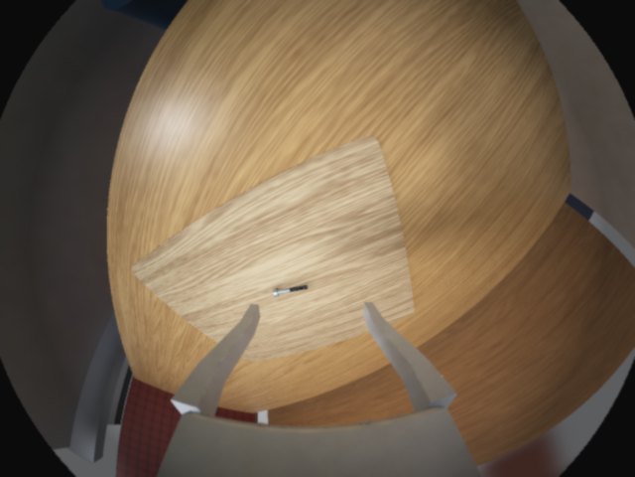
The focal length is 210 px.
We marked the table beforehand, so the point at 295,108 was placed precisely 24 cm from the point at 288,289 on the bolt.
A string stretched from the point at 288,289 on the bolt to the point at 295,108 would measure 24 cm.
